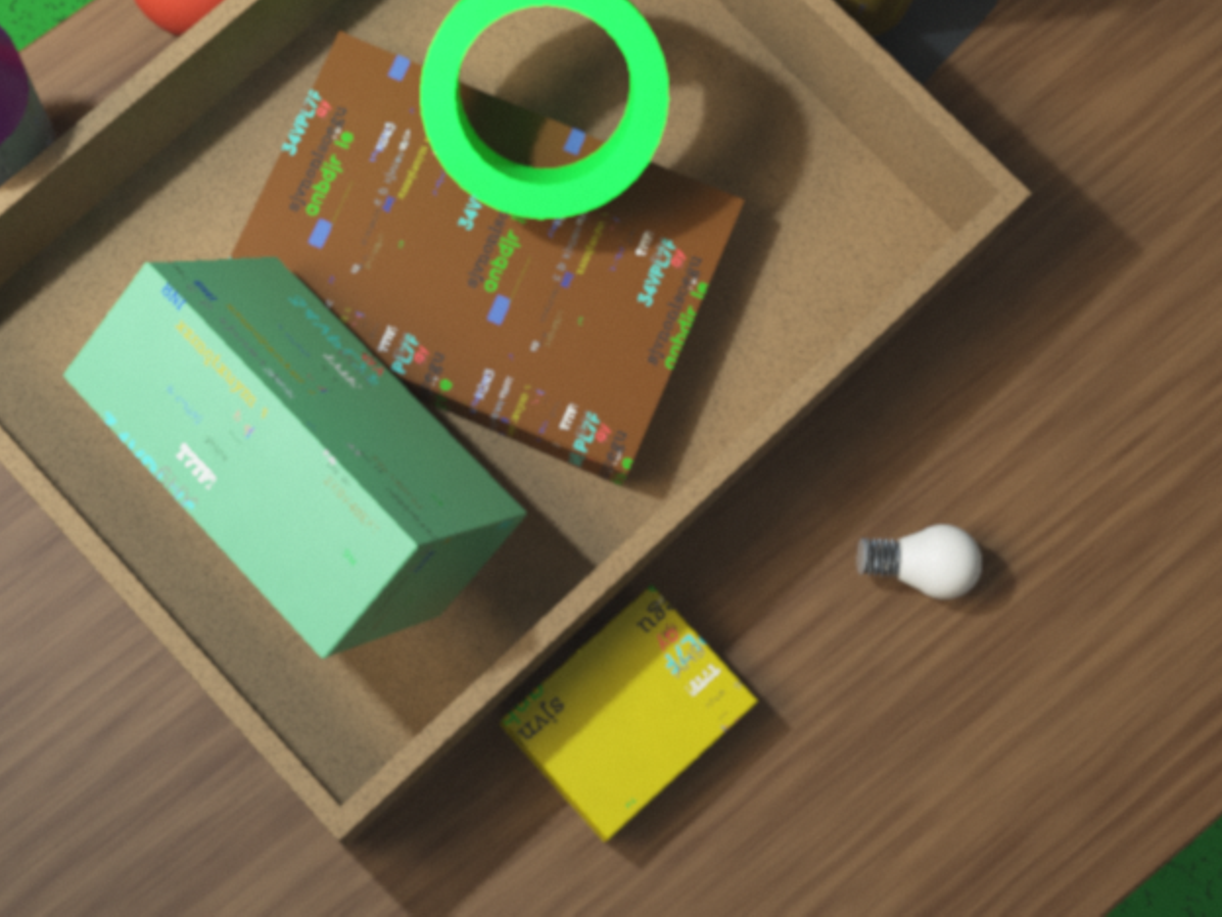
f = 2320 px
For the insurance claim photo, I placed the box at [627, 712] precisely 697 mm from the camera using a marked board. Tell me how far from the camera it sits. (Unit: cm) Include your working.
Depth ~ 69.7 cm (as stated)
Answer: 69.7 cm
